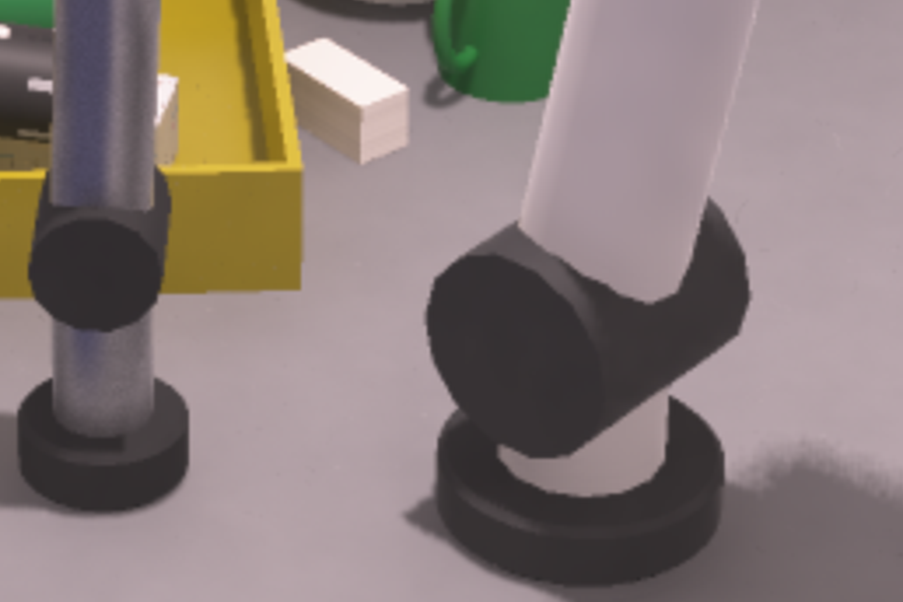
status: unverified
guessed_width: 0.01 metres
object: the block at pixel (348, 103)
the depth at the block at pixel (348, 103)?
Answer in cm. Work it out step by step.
Physical size: about 4.9 cm
Opposite edges: (319, 139), (366, 65)
Apparent size = sqrt((366 - 319)^2 + (139 - 65)^2) = 88 px
Focal length: about 4370 px
Distance = focal length * physical size / apparent size = 4370 * 4.9 / 88 = 243.3 cm
